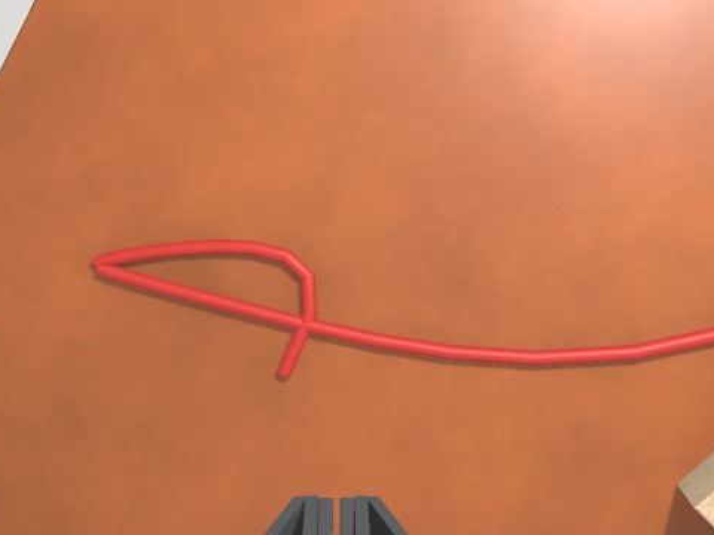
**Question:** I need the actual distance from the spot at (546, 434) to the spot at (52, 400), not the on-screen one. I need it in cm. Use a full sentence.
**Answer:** A straight line from the spot at (546, 434) to the spot at (52, 400) would be 22.6 centimetres long.

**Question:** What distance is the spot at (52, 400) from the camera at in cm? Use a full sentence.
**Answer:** The camera sees the spot at (52, 400) at a depth of 43.8 centimetres.

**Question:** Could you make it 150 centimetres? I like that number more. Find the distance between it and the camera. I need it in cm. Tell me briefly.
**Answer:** The camera depth at the spot at (52, 400) is 43.8 centimetres.

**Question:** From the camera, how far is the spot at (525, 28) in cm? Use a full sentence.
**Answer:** Along the camera's viewing axis, the spot at (525, 28) is 40.1 centimetres out.

